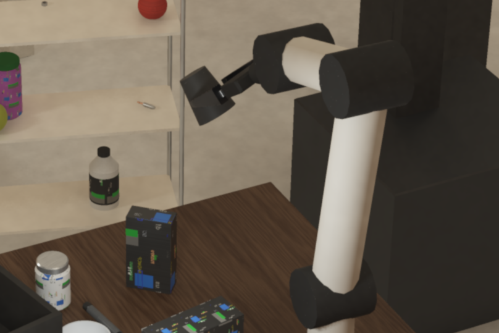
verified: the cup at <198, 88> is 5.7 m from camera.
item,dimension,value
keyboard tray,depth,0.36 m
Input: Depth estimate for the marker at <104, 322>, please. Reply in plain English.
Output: The distance from the camera to the marker at <104, 322> is 5.54 m.
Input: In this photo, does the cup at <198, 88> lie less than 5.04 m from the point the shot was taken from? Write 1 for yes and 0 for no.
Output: 0
